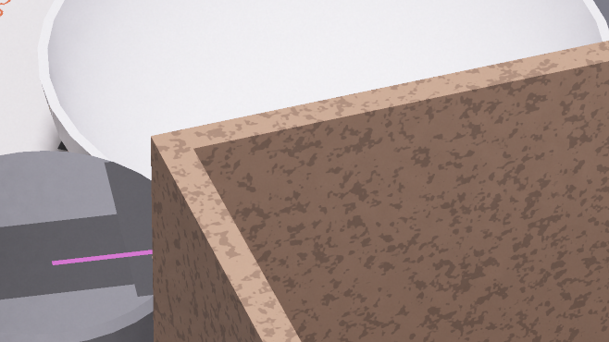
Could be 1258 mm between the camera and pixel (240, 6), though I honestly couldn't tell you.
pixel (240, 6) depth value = 1009 mm.
